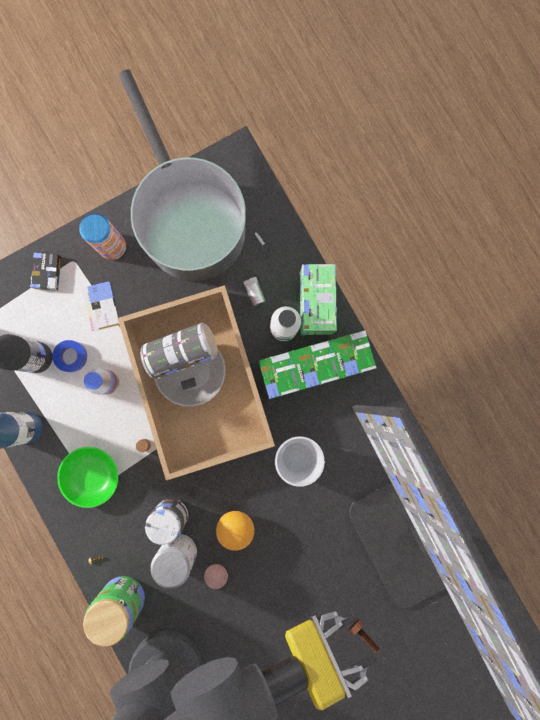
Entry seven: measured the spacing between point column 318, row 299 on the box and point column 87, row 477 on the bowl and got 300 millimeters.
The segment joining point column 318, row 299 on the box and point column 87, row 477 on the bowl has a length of 300 millimeters.
